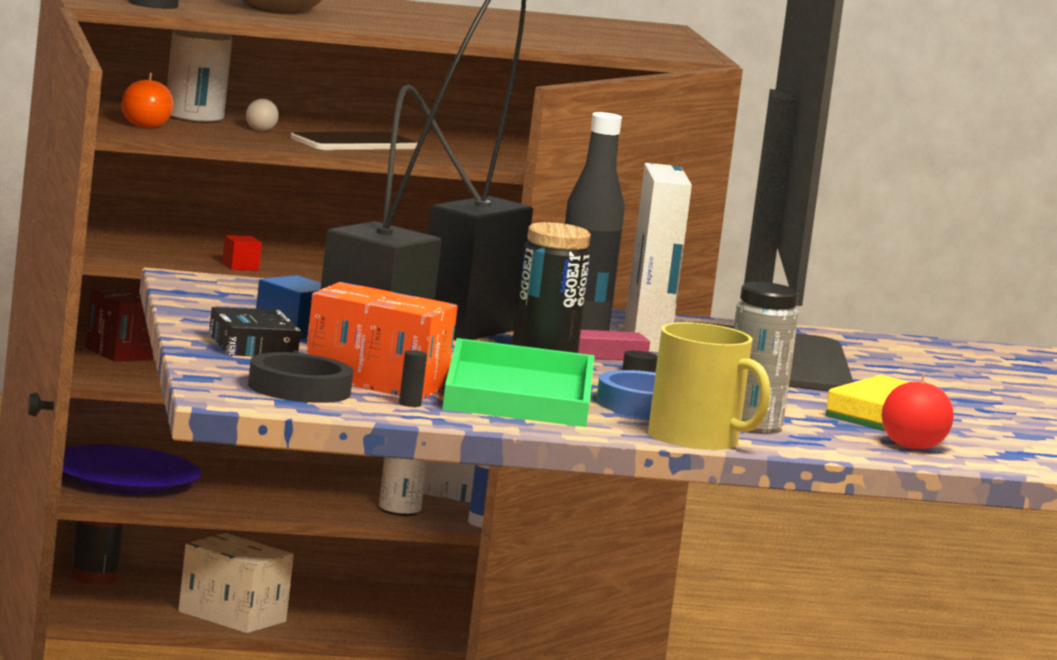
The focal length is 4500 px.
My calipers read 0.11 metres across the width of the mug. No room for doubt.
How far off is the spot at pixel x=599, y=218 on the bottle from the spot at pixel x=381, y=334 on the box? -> About 0.4 metres.
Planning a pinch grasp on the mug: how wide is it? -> 0.11 metres.
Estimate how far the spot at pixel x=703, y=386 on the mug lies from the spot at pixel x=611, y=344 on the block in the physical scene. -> About 0.34 metres.
